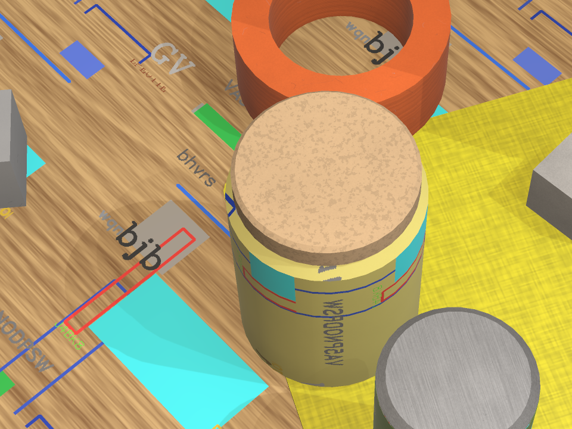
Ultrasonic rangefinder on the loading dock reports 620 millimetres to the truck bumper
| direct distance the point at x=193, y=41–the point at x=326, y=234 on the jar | 257 millimetres |
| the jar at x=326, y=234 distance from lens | 617 millimetres |
